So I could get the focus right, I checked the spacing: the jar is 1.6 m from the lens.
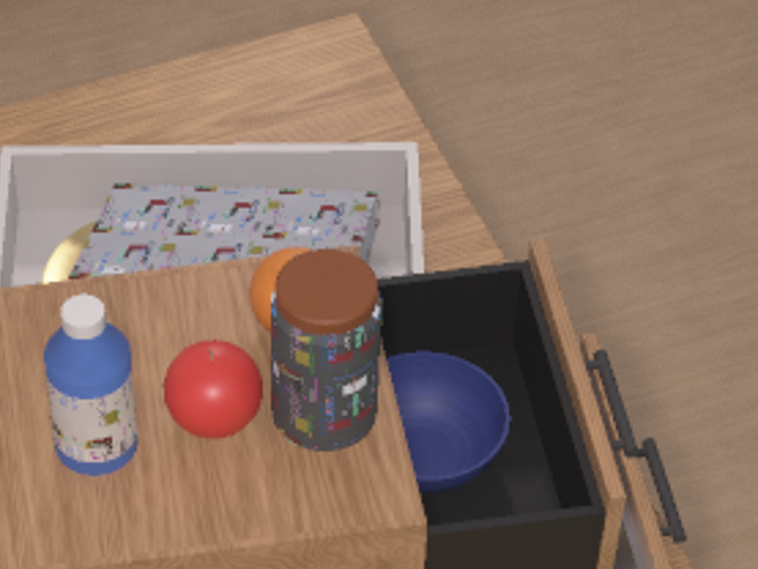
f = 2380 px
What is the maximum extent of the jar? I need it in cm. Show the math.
Distance = 160.0 cm (from the question)
Endpoints: (327, 250), (327, 450)
Apparent span = 450 - 250 = 200 px
True span = distance * apparent span / focal length = 160.0 * 200 / 2380 = 13.4 cm
